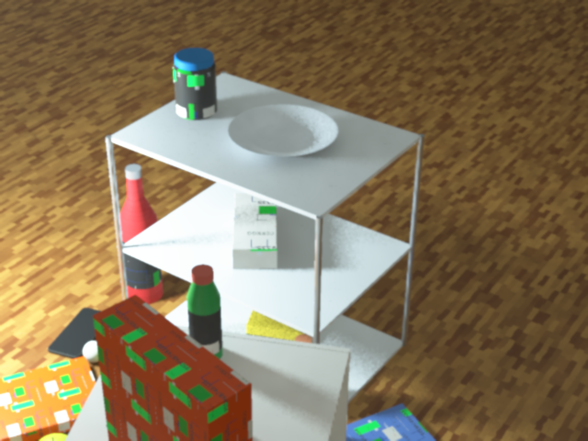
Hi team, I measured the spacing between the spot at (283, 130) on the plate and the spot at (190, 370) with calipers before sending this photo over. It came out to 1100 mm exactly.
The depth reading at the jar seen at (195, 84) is 2360 mm.
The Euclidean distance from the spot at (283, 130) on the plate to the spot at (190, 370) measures 1100 mm.
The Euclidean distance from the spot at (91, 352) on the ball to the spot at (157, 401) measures 1254 mm.
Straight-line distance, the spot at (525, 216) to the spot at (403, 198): 385 mm.
